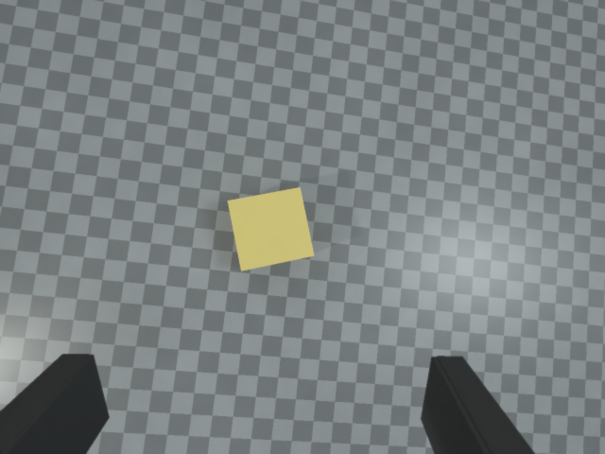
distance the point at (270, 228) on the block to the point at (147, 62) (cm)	15.5
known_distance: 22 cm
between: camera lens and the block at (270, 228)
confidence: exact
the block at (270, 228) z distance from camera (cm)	22
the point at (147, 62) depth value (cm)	24.5
